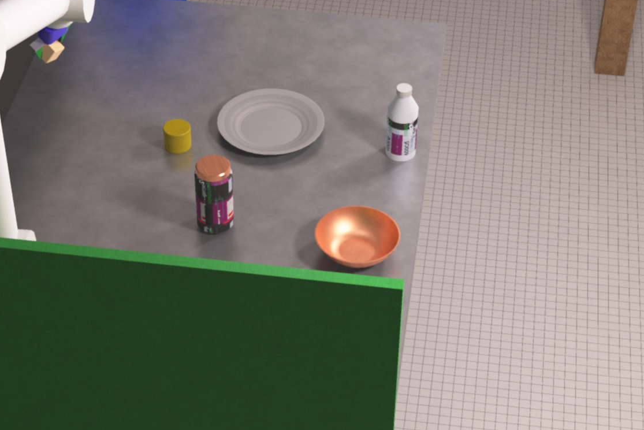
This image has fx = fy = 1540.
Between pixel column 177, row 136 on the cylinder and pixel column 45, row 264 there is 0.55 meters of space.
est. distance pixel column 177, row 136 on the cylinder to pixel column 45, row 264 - 0.55 meters.
